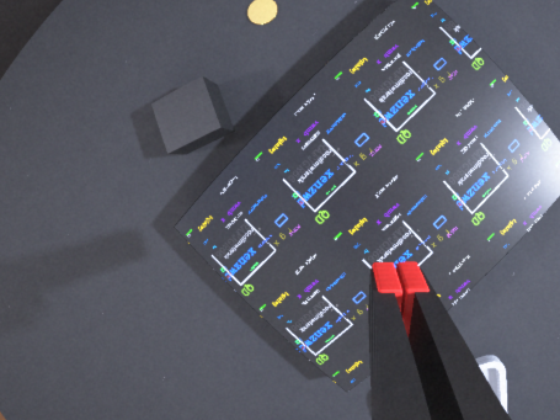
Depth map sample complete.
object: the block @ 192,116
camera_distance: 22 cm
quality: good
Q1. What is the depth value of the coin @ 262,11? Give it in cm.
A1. 22.8 cm

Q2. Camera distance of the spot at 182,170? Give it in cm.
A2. 25.6 cm

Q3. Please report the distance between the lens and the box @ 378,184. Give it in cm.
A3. 20.3 cm

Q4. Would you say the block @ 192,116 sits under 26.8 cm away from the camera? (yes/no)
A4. Yes

